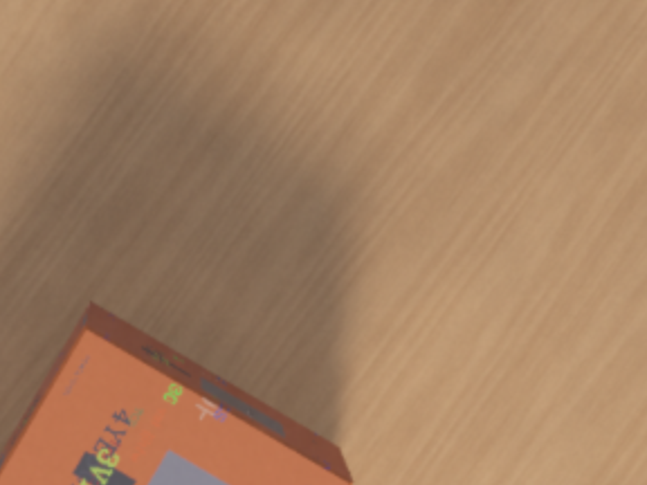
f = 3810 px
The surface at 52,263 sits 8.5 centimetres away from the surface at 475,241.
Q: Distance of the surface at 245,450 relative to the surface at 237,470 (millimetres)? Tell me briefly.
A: 4 mm
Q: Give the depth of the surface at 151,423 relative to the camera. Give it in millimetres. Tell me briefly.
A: It's 710 mm away.
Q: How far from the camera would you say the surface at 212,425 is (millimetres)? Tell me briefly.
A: The camera is 710 mm from the surface at 212,425.
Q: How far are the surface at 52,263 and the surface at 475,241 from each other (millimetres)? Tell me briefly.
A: It comes to 85 mm.
